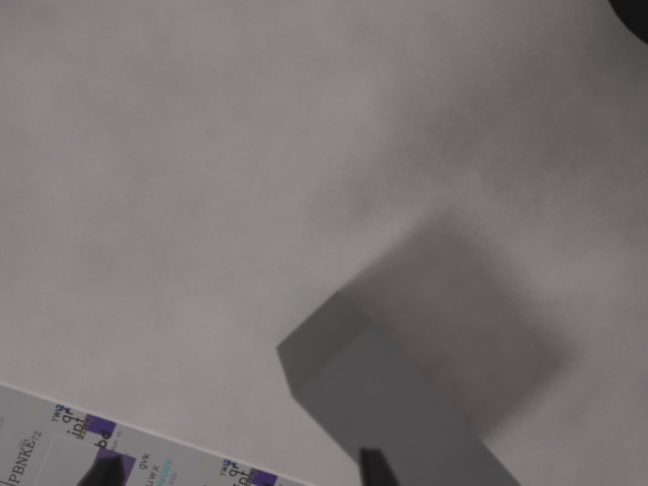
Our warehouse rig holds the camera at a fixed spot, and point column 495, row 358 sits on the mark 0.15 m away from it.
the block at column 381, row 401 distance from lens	0.106 m
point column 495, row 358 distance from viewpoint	0.15 m
